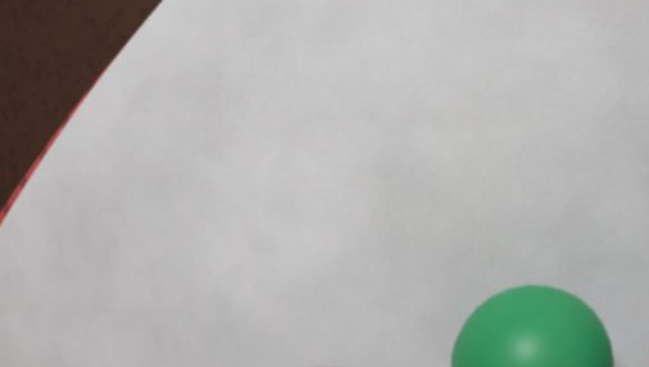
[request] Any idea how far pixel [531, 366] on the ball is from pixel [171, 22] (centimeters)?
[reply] 15.1
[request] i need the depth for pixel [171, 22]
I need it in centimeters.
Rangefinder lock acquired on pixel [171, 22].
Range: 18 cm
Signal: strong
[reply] 18
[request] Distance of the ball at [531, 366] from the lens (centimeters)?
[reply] 10.5
